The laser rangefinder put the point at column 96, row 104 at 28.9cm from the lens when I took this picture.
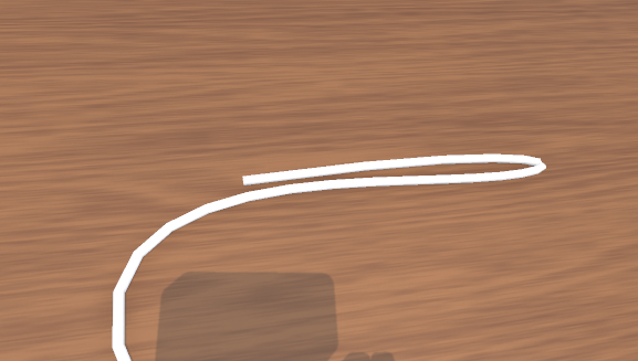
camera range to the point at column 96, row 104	28.9cm
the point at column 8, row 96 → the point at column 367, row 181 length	17.9cm
